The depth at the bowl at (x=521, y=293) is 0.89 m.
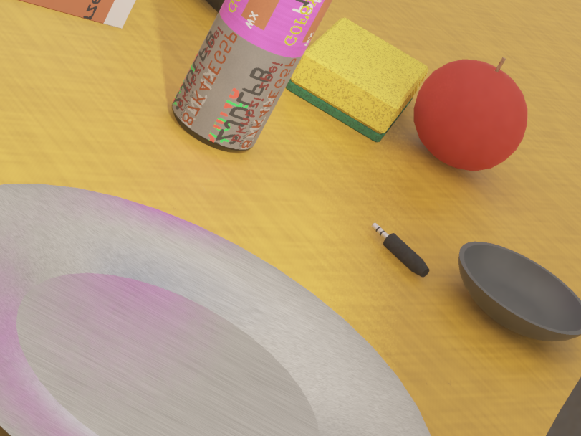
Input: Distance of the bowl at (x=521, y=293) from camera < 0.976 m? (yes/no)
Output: yes
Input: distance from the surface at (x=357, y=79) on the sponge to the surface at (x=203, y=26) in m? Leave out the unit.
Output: 0.094
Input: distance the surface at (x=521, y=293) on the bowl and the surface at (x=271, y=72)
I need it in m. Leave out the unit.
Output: 0.164
